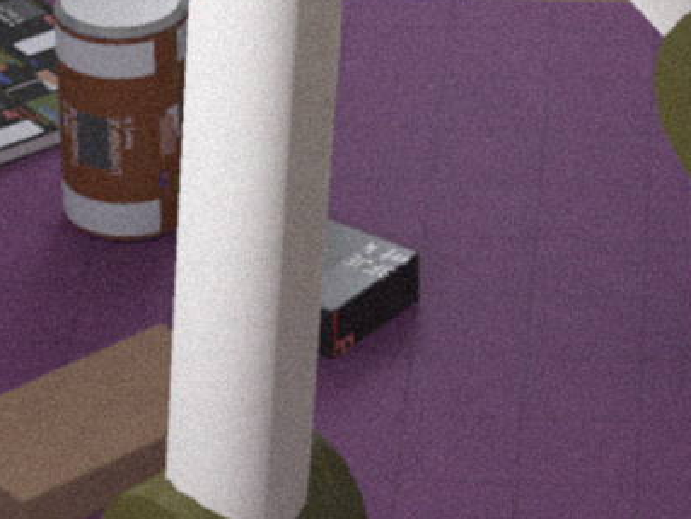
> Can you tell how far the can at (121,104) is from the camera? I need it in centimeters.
233 cm.
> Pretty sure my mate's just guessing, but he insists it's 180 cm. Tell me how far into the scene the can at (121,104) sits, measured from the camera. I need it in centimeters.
233 cm.
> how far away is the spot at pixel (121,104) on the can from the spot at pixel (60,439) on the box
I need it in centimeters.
22 cm.
